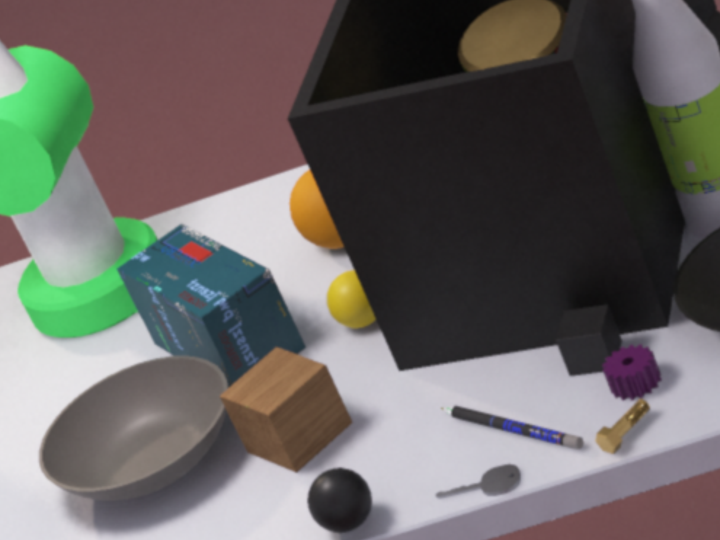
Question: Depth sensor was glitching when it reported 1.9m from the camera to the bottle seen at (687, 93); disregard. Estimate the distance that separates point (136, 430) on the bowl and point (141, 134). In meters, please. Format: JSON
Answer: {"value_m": 2.03}

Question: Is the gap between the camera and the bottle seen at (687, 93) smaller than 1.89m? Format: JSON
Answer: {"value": true}

